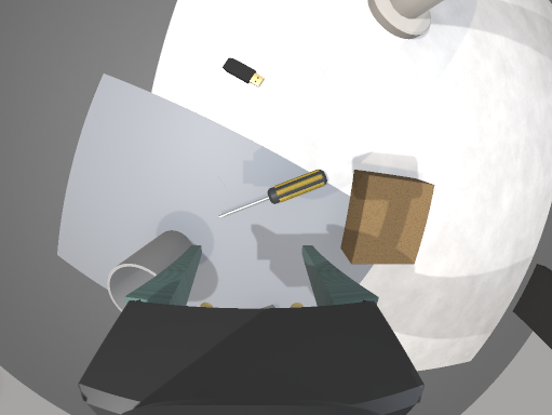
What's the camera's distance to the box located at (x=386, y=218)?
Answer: 259 millimetres.
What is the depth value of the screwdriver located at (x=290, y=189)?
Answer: 268 millimetres.
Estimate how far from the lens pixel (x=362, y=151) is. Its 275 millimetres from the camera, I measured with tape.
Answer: 275 millimetres.
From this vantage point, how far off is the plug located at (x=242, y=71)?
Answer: 234 millimetres.
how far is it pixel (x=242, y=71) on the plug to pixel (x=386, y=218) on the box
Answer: 220 millimetres.
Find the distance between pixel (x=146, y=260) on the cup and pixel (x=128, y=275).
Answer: 54 millimetres.
